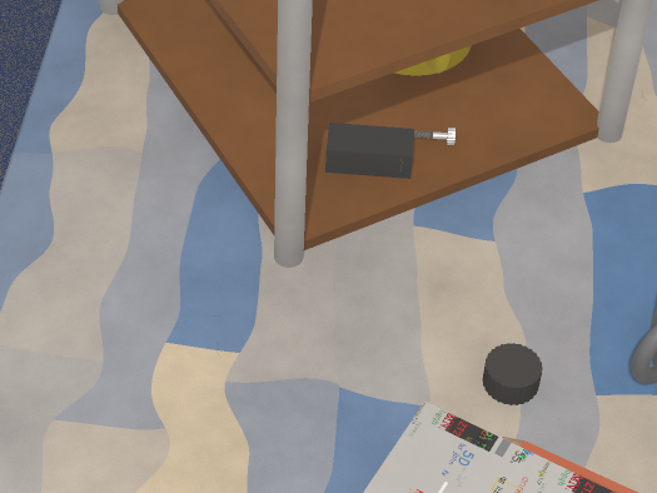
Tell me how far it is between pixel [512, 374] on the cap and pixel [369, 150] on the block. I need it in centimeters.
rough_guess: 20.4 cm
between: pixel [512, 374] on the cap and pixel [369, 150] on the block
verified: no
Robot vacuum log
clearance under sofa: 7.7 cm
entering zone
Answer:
Approximately 19.2cm
